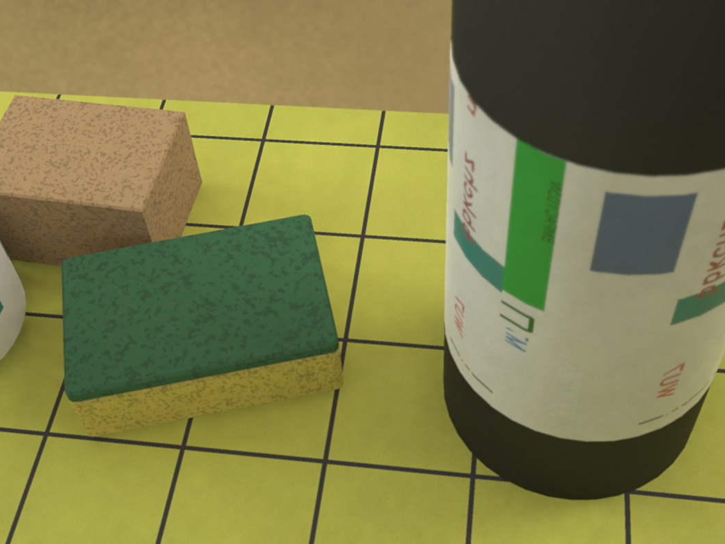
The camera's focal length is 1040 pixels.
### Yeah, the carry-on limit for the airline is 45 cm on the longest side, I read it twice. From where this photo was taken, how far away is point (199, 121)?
46.4 cm

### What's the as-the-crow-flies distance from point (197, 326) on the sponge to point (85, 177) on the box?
7.7 cm

